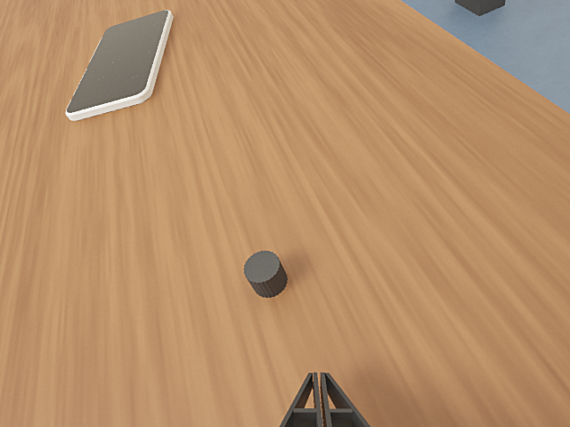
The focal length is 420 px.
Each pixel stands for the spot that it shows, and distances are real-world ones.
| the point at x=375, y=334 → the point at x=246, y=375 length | 5.6cm |
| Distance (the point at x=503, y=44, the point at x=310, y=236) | 190cm |
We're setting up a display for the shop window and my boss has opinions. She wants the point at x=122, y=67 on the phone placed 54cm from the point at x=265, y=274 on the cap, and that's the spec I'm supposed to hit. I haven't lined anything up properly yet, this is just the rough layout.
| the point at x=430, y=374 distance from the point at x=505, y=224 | 7.7cm |
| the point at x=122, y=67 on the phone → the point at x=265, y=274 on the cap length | 28.2cm |
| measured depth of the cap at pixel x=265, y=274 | 18.6cm |
